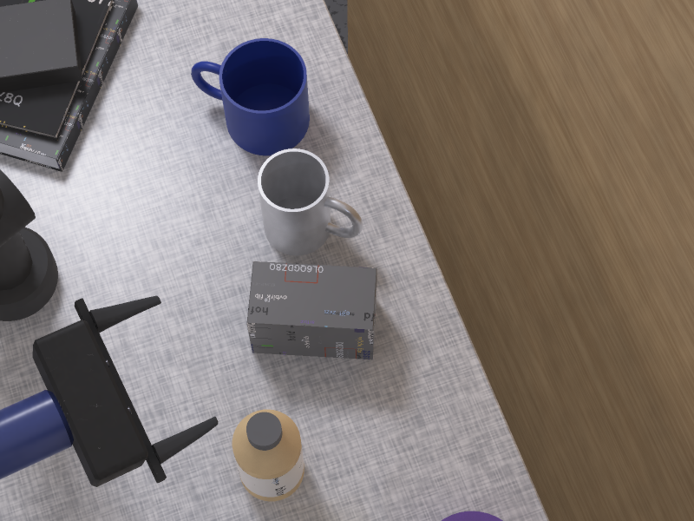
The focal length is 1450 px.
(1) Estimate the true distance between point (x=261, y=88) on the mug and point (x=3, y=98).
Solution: 0.9 ft
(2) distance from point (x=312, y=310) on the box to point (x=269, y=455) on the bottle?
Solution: 0.5 ft
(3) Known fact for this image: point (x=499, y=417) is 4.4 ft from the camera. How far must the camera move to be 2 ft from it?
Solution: 2.4 ft
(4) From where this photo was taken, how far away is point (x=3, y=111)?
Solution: 4.7 ft
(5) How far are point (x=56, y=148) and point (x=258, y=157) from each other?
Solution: 0.7 ft
